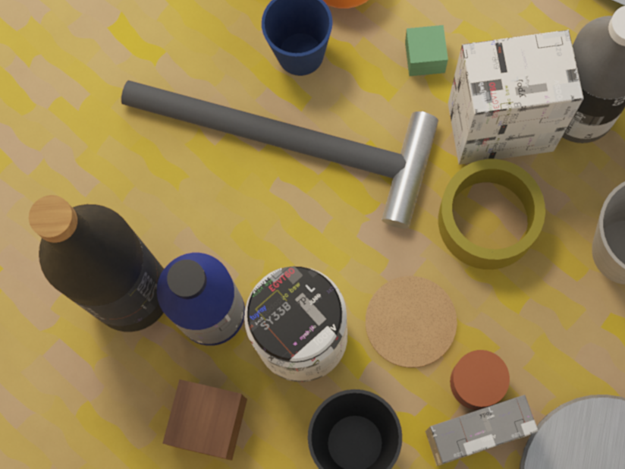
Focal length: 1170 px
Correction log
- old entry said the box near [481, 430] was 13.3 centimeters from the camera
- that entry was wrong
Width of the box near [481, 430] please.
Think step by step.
Distance from the camera ~ 99.0 cm
Endpoints: (475, 411), (487, 448)
Size in pixels = sqrt((487 - 475)**2 + (448 - 411)**2) = 39 px
Real size = distance from the camera * size in pixels / focal length = 99.0 * 39 / 1170 = 3.3 cm
